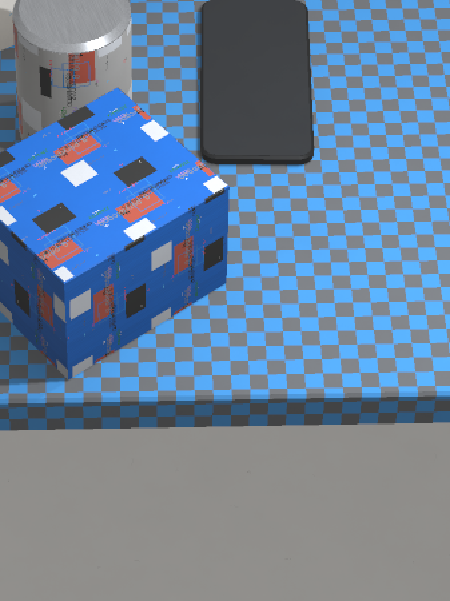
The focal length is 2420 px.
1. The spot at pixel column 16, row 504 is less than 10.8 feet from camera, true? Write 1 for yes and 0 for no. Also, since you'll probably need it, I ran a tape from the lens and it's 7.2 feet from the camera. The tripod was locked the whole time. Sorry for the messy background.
1
